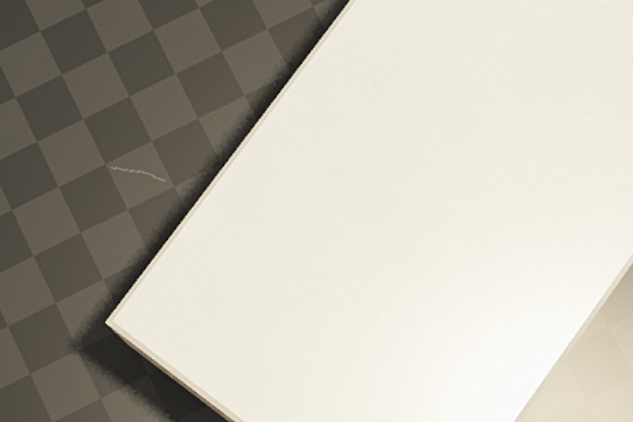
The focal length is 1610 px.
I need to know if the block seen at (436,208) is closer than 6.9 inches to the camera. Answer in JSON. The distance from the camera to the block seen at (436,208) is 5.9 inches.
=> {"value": true}
